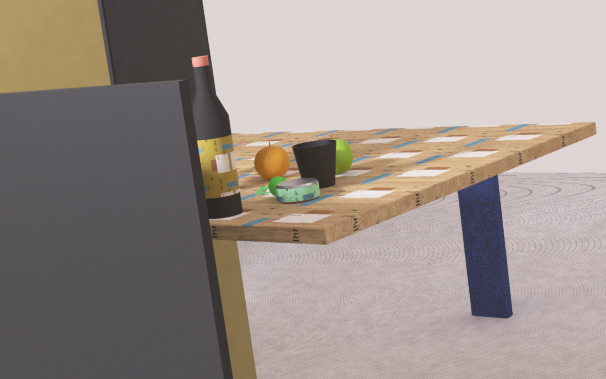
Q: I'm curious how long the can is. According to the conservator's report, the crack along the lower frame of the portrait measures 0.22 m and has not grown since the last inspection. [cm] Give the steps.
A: Distance from the camera: about 230.6 cm
Opposite edges: (276, 194), (318, 187)
Apparent size = sqrt((318 - 276)^2 + (194 - 187)^2) = 43 px
Focal length: about 1200 px
Real size = distance from the camera * apparent size / focal length = 230.6 * 43 / 1200 = 8.3 cm
